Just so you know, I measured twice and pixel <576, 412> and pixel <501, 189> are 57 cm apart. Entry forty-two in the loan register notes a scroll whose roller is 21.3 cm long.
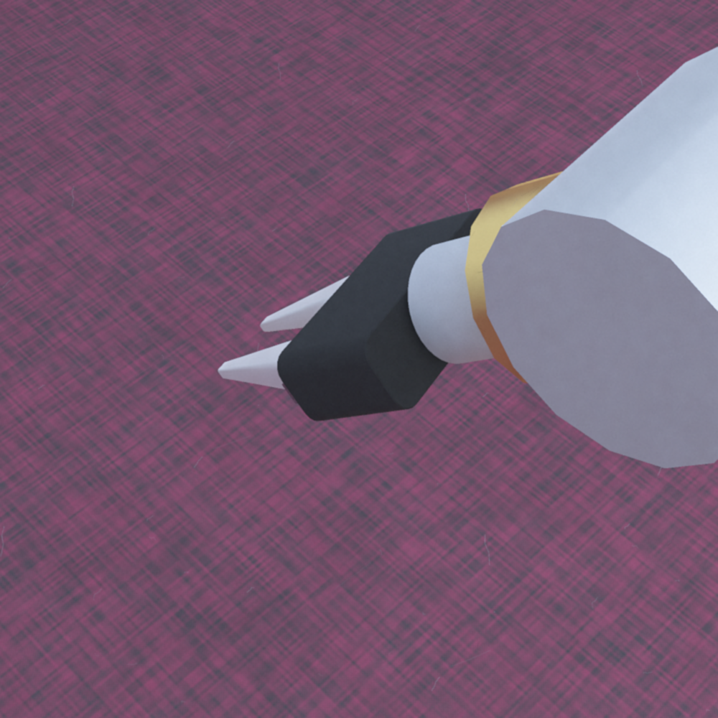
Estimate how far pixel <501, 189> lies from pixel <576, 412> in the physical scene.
57 cm
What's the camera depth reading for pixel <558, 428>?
Approx. 75.4 cm
